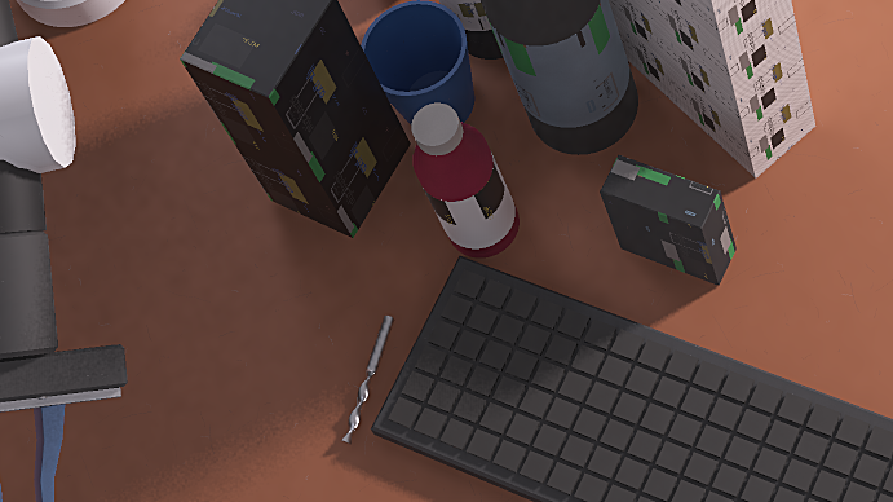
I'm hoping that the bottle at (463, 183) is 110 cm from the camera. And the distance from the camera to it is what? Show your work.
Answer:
True size ≈ 4.7 cm
Opposite edges: (428, 196), (495, 162)
Apparent size = √((495 - 428)² + (196 - 162)²) = 75 px
Focal length ≈ 2370 px
Depth = focal length × true size / apparent size = 2370 × 4.7 / 75 = 148.5 cm
